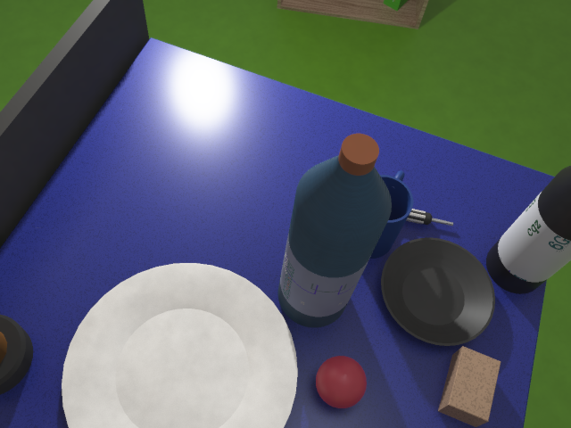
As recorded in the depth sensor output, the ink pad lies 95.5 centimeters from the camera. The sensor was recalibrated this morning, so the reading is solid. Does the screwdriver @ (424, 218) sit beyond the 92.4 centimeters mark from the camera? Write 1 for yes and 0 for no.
0
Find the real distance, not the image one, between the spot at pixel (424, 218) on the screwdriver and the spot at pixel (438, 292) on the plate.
They're about 10.2 centimeters apart.
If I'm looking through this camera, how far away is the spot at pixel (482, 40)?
222.9 centimeters.
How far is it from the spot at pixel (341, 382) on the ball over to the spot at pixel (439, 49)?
That's roughly 183.9 centimeters.
